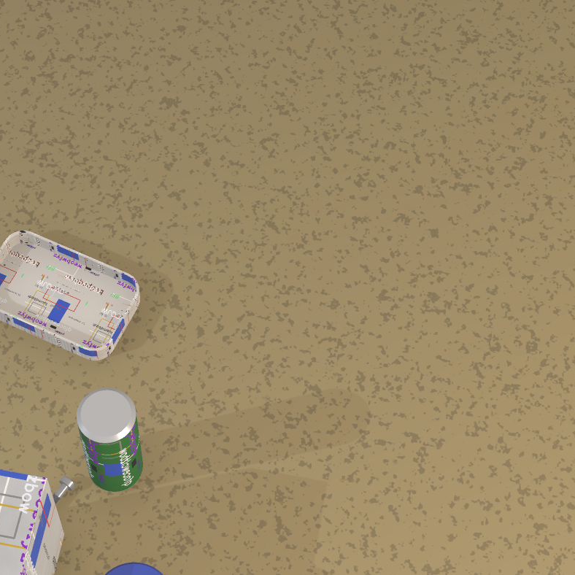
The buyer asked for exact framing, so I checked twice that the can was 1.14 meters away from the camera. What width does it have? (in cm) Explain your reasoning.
Depth = 114.0 cm (as stated)
Edges: (82, 445), (139, 434)
Apparent span = √((139 − 82)² + (445 − 434)²) = 58 px
Focal length ≈ 1410 px
True span = depth × apparent span ÷ focal length = 114.0 × 58 ÷ 1410 = 4.7 cm
